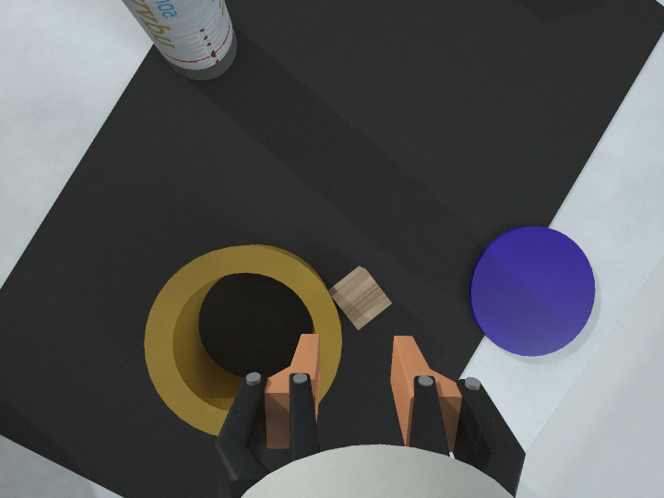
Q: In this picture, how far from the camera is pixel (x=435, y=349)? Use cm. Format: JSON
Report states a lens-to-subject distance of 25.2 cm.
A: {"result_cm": 25.2}
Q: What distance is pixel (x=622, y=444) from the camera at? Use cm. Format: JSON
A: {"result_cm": 117.3}
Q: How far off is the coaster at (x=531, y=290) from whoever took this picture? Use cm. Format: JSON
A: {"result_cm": 25.2}
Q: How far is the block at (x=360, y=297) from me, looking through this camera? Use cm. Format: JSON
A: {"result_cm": 21.9}
